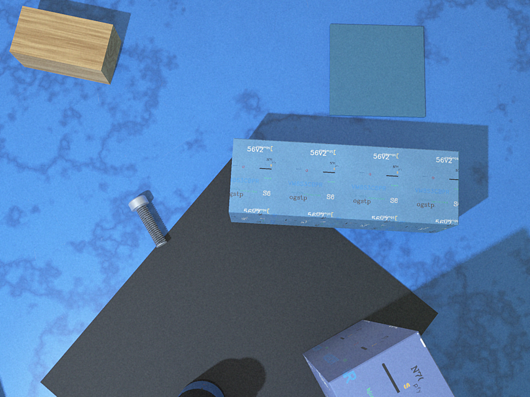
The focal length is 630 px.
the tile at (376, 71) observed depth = 65.1 centimeters
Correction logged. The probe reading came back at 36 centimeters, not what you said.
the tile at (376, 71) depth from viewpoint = 36 centimeters
